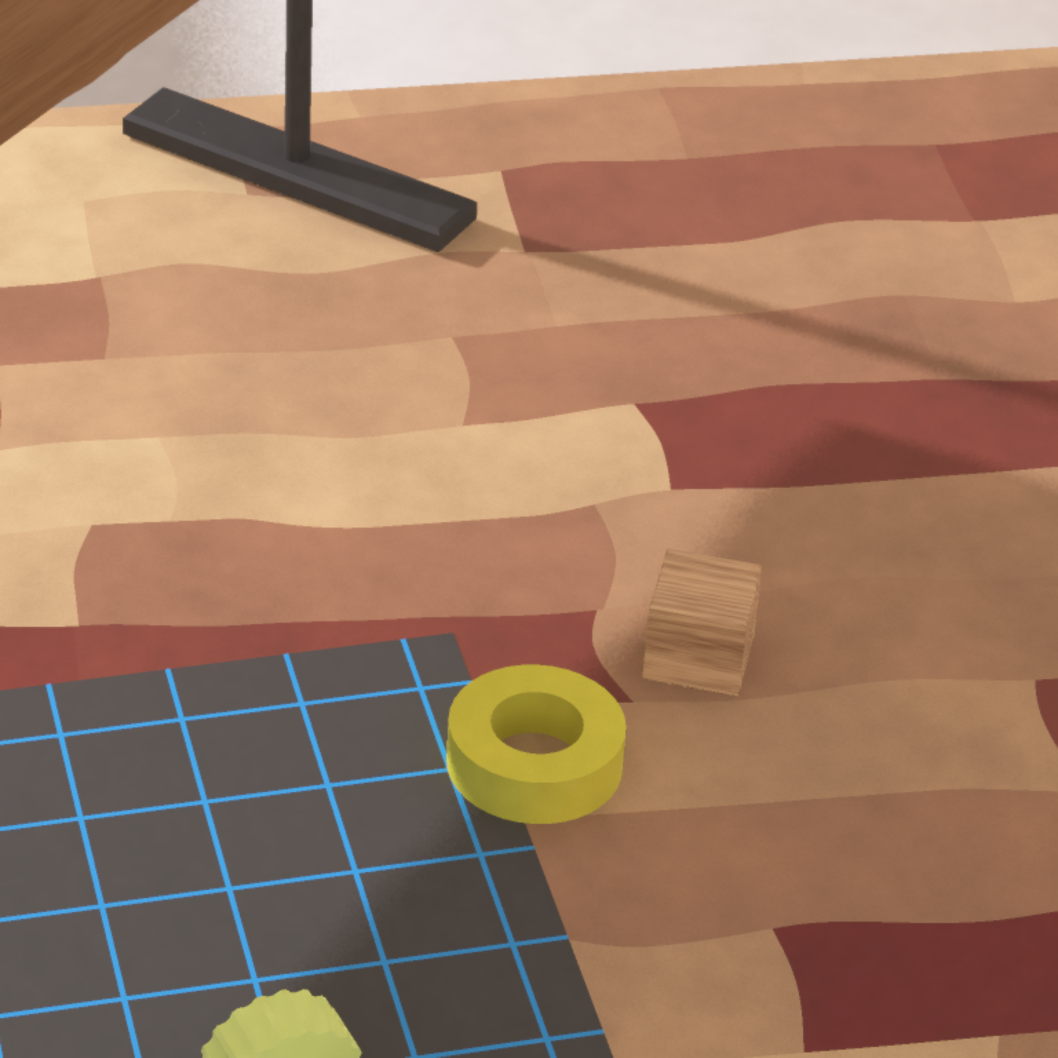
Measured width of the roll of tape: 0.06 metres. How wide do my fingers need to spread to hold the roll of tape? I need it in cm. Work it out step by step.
Physical size = 6.0 cm (given)
There's nothing to calculate: the width is 6.0 cm.
